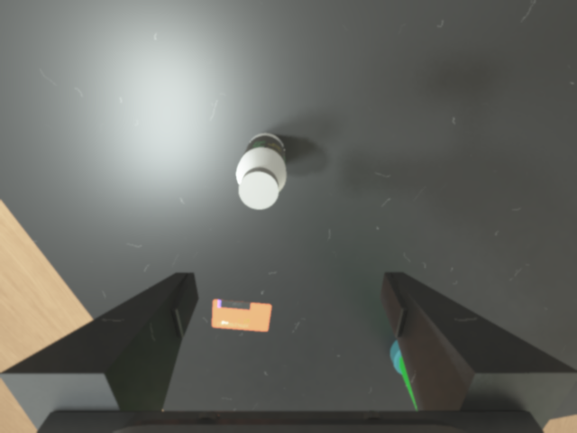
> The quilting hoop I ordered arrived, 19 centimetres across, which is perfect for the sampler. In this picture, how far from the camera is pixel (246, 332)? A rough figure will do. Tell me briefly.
The distance from the camera to pixel (246, 332) is 46 centimetres.
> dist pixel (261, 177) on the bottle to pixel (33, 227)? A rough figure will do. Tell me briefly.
The segment joining pixel (261, 177) on the bottle and pixel (33, 227) has a length of 35 centimetres.
